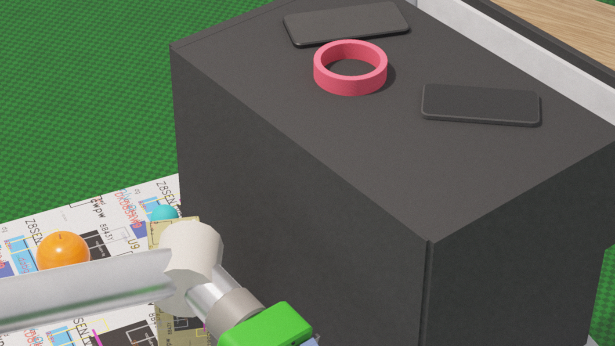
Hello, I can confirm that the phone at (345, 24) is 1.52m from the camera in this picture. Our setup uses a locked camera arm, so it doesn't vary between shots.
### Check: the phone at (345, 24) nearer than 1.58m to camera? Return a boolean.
true

